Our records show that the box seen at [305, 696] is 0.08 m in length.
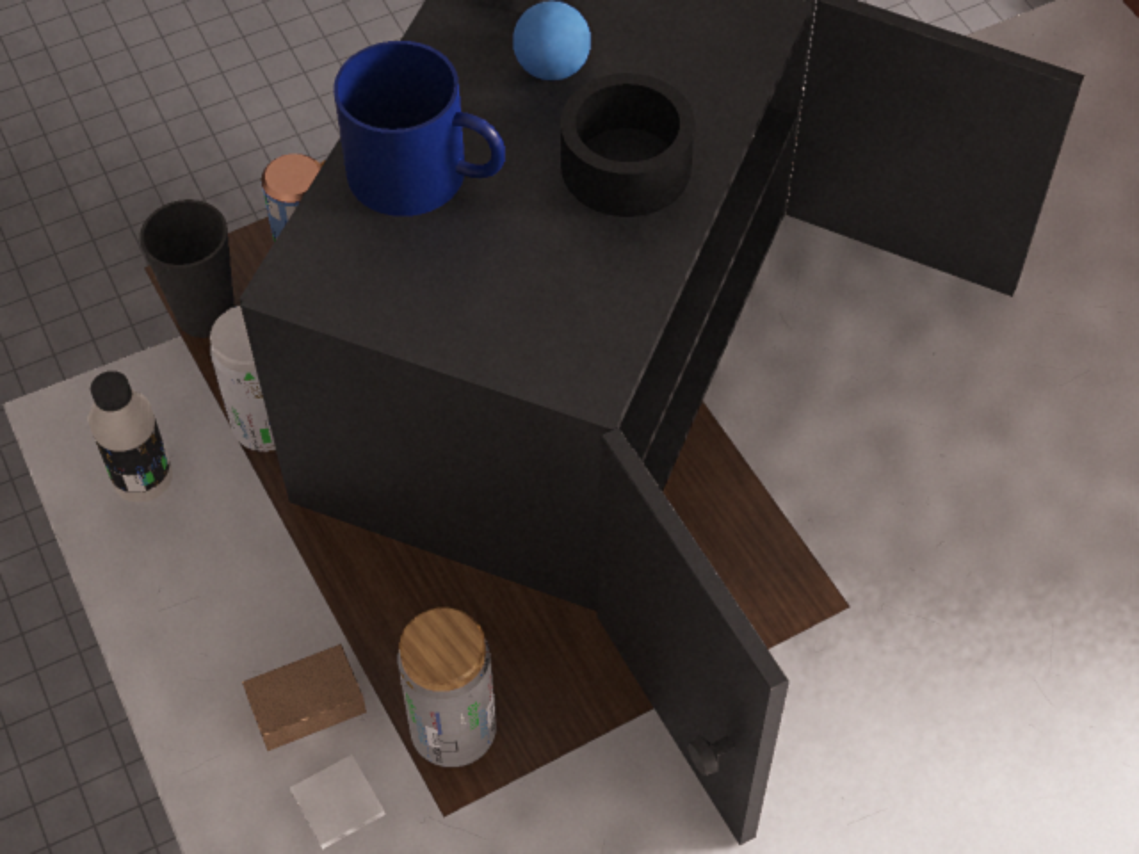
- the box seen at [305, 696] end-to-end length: 0.08 m.
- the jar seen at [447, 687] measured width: 0.06 m.
